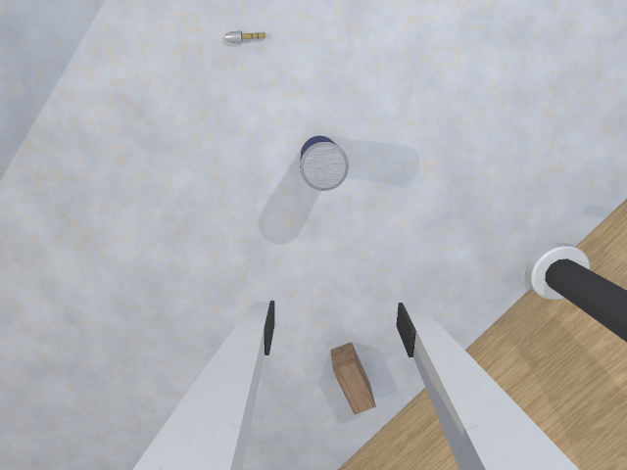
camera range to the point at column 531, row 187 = 0.554 m
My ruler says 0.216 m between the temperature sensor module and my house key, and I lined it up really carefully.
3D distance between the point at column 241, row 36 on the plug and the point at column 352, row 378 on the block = 0.507 m
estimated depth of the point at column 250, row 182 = 0.541 m
